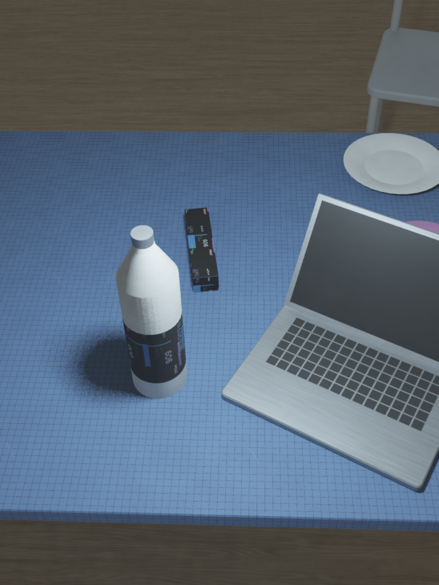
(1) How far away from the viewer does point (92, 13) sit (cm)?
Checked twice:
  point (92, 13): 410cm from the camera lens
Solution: 410cm
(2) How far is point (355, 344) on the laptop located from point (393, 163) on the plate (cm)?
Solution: about 59.9cm
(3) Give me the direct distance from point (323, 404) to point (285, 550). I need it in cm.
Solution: about 80.3cm
